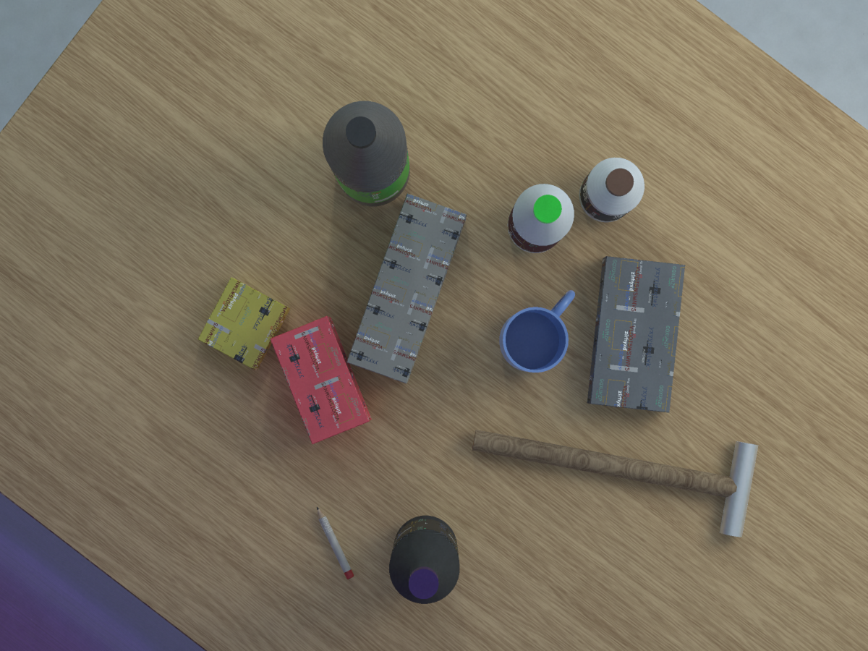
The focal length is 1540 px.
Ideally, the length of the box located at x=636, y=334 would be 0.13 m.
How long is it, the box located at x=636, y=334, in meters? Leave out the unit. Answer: 0.17
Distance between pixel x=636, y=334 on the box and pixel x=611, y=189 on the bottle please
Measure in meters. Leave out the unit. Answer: 0.19
